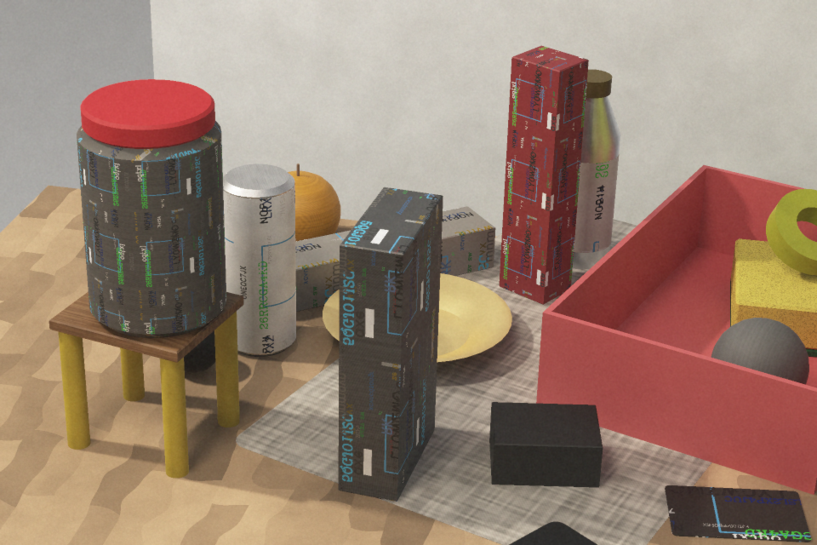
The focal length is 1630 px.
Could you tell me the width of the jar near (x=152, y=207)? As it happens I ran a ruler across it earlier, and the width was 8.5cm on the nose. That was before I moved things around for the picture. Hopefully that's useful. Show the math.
Actual size = 8.5 cm (your figure)
So the width is 8.5 cm.
